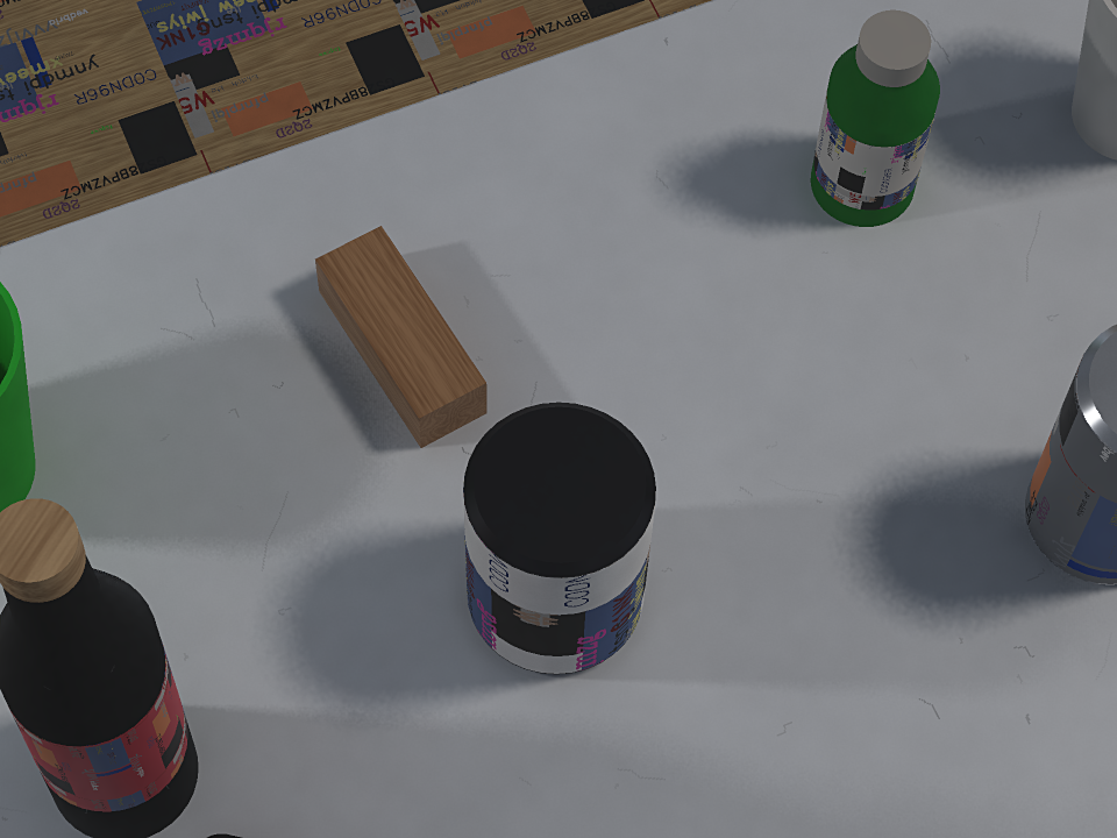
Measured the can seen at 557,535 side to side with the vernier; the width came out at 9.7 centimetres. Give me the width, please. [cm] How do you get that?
Physical size: about 9.7 cm (given)
There's nothing to calculate: the width is 9.7 cm.
